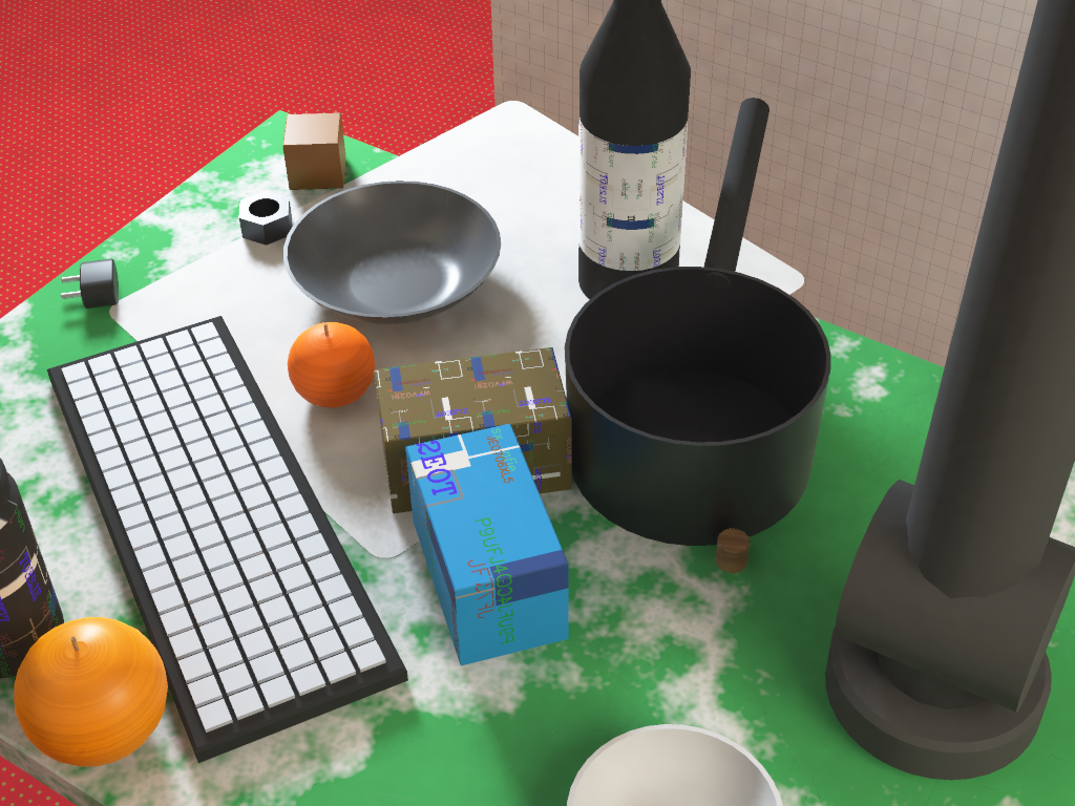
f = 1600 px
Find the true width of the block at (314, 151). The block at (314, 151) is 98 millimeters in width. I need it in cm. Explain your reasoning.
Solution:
Actual size ~ 9.8 cm (your figure)
So the width is 9.8 cm.
